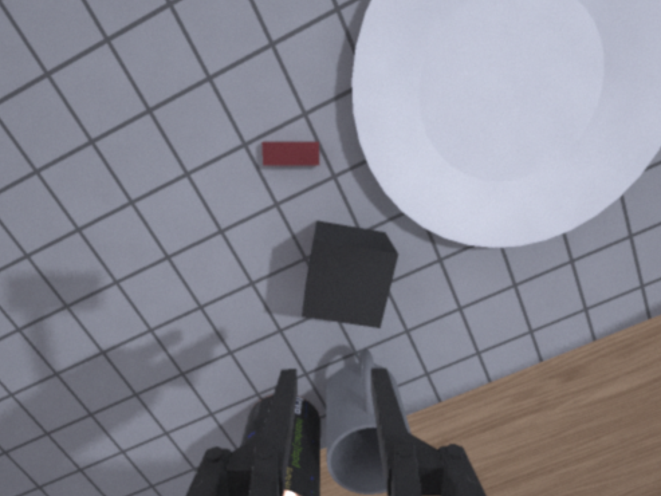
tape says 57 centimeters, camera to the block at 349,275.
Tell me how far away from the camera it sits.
57 centimeters.

